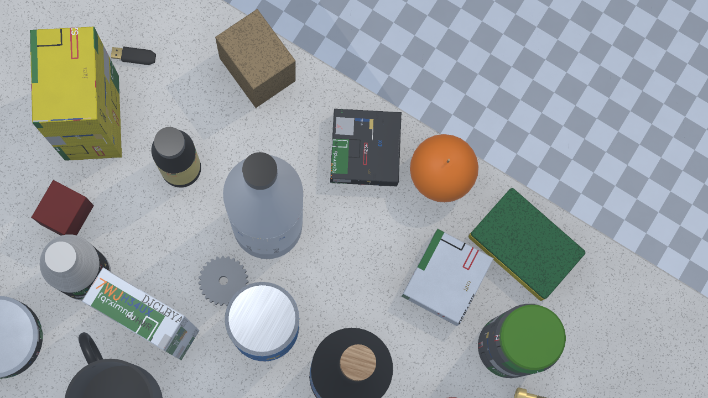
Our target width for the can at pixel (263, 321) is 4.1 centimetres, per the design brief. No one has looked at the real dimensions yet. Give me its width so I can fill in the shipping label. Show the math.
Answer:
Depth ≈ 124.1 cm
Endpoints: (225, 321), (298, 321)
Apparent size = 298 - 225 = 73 px
Focal length ≈ 1250 px
True size = depth · apparent size / focal length = 124.1 · 73 / 1250 = 7.2 cm
